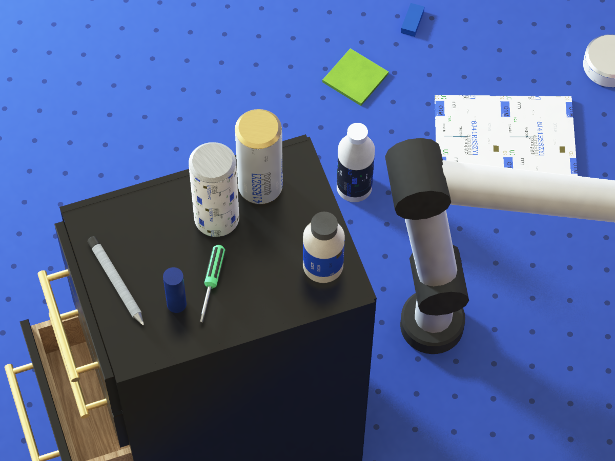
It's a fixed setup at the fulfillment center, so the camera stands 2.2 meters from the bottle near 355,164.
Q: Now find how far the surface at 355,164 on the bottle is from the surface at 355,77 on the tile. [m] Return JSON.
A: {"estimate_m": 0.21}
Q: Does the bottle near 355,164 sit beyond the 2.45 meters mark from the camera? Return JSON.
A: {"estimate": false}
